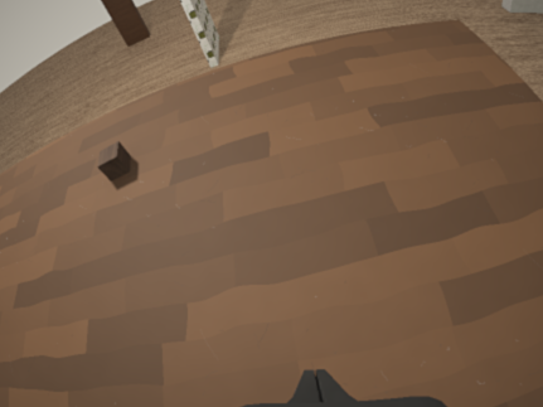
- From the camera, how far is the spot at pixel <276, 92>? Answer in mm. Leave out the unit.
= 363
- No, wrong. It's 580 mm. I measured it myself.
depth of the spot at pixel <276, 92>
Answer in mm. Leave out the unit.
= 580
